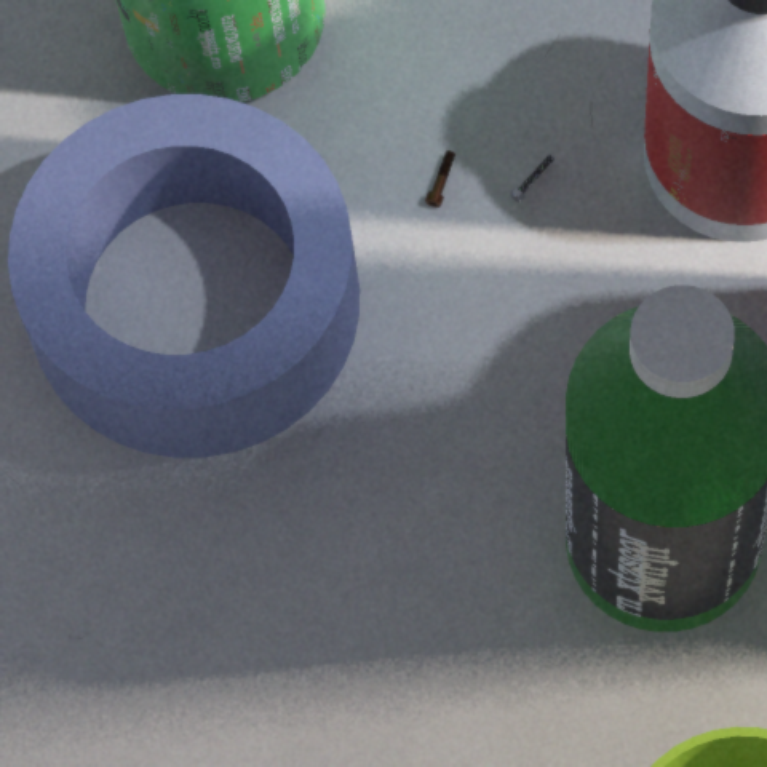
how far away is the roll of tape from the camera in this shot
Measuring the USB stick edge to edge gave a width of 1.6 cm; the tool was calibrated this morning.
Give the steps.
Physical size ≈ 11.3 cm
Edges: (26, 329), (349, 222)
Size in the image = √((349 − 26)² + (329 − 222)²) = 340 px
Focal length ≈ 3340 px
Depth = focal length × physical size / size in the image = 3340 × 11.3 / 340 = 111.0 cm
